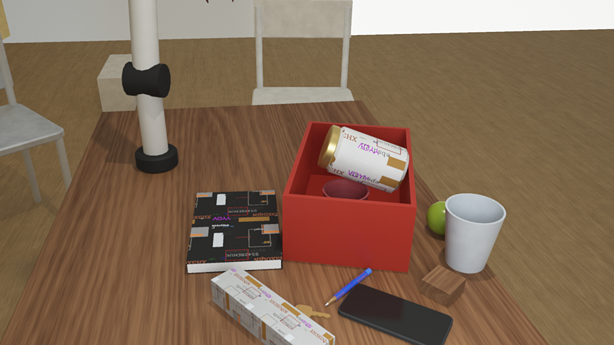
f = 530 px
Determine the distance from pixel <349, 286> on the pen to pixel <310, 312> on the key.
about 78 millimeters
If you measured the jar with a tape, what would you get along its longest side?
about 144 millimeters
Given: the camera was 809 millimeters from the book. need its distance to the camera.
809 millimeters
